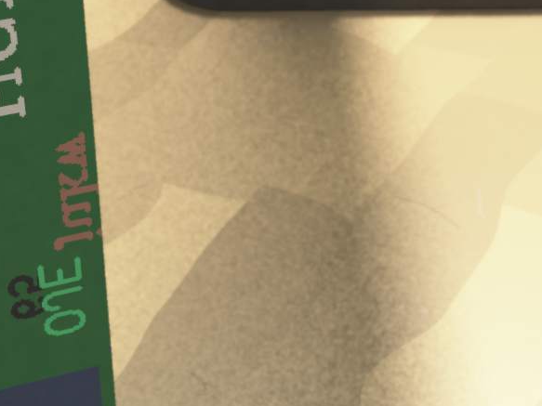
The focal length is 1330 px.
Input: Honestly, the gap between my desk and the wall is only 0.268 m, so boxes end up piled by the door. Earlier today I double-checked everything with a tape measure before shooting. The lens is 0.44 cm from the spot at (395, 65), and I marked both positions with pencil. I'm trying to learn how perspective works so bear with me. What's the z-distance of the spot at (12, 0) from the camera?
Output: 0.17 m.
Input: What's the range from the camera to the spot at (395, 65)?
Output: That 0.44 cm doesn't fit this picture. I'd estimate 0.441 m.
